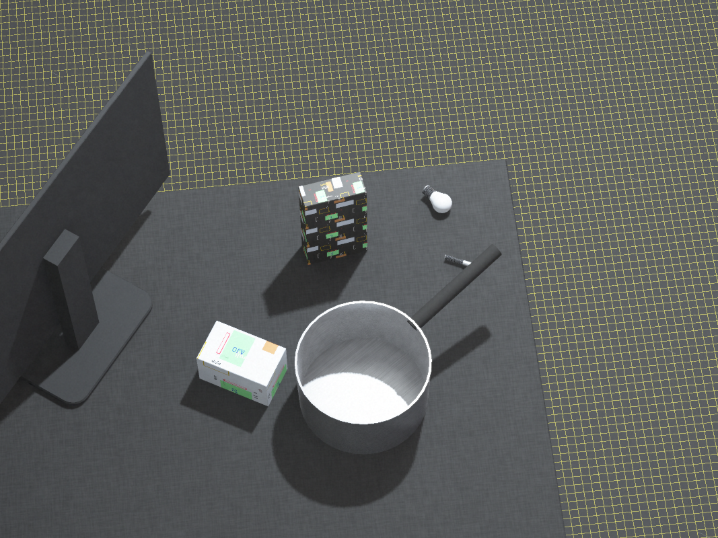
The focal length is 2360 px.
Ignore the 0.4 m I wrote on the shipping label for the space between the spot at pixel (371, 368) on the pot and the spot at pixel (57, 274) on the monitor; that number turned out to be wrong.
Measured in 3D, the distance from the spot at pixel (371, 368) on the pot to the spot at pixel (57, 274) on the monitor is 0.5 m.
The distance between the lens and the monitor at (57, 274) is 3.4 m.
